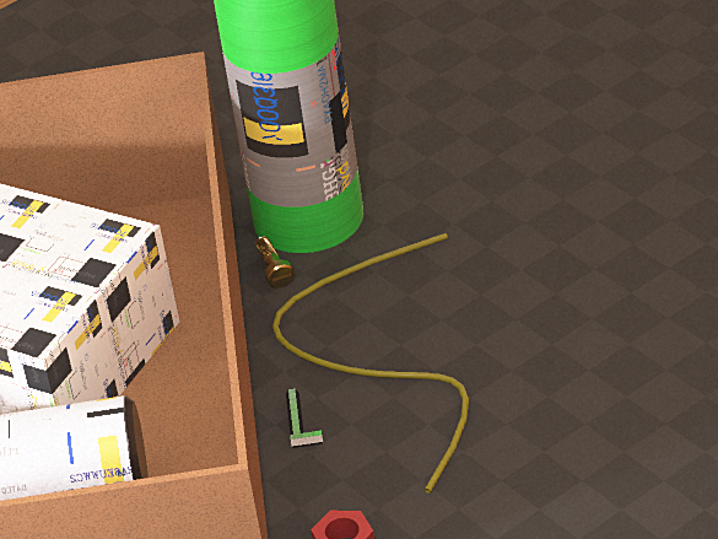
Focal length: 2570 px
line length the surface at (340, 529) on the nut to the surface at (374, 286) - 0.2 metres
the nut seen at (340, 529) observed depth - 1.5 metres
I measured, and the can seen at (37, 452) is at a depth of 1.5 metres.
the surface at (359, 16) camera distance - 1.9 metres
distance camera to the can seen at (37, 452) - 1.5 metres
